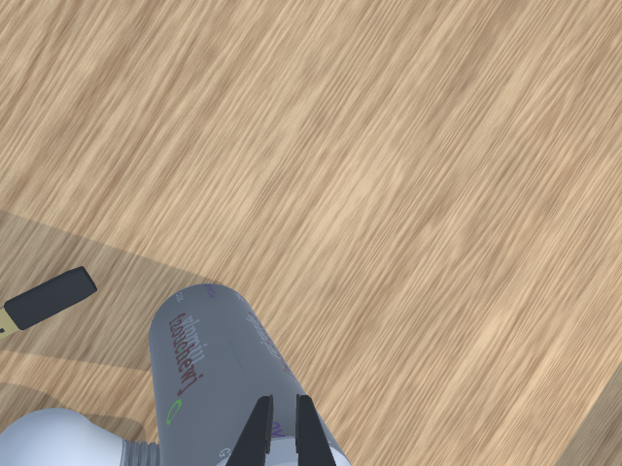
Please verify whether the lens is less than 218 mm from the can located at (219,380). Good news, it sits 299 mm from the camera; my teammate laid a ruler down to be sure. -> No.
